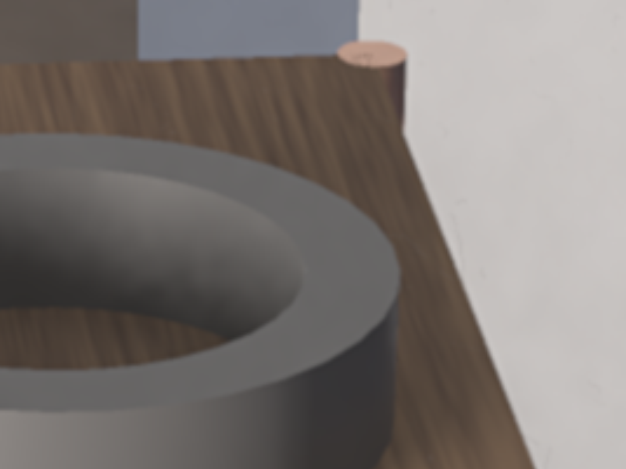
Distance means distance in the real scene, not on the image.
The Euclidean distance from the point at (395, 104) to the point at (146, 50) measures 299.5 cm.
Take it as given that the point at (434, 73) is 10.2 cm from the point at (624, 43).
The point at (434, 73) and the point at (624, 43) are 10.2 cm apart.
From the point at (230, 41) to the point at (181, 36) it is 5.1 cm.
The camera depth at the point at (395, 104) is 113.5 cm.
